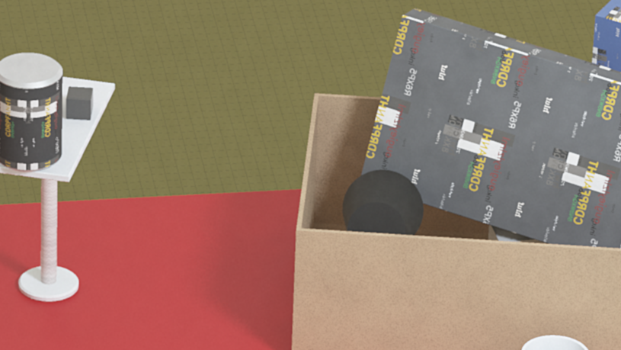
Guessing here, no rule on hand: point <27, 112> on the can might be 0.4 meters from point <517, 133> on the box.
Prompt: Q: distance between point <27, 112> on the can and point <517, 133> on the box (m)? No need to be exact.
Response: 0.6

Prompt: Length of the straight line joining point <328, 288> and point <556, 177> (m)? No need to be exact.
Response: 0.3

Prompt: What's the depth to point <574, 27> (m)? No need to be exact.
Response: 7.9

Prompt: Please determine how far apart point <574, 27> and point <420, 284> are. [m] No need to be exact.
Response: 2.6

